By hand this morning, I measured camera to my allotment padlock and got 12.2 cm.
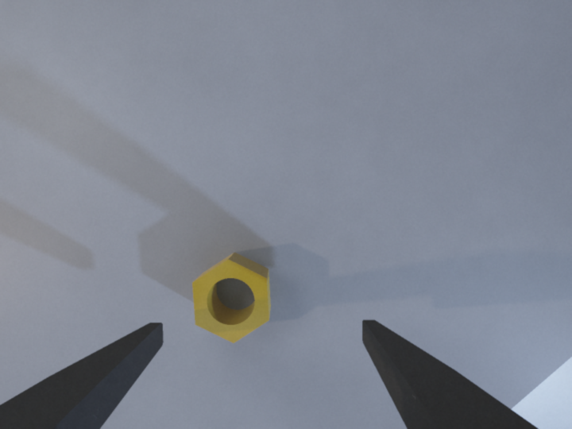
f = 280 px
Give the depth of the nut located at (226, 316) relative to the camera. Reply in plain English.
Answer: About 15.2 cm from the camera.
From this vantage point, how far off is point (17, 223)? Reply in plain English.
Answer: Depth: 16 cm.
